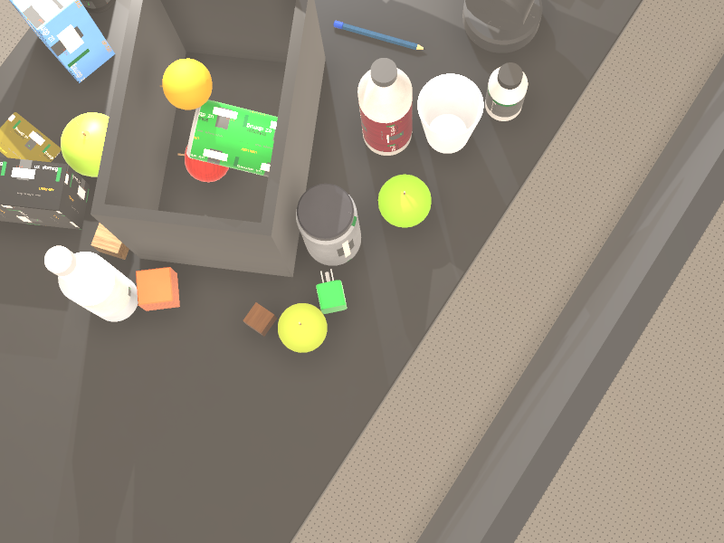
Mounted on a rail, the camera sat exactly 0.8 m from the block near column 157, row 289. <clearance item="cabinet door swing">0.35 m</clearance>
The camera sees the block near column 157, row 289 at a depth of 0.8 m.
